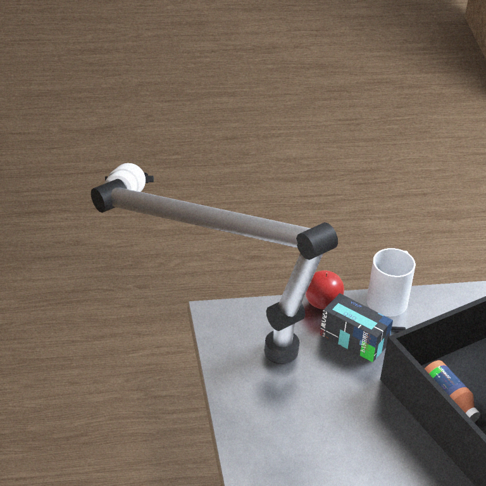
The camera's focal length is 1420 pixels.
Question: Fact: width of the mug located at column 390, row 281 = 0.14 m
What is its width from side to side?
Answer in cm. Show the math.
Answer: Actual span = 14.0 cm (your figure)
Answer: 14.0 cm
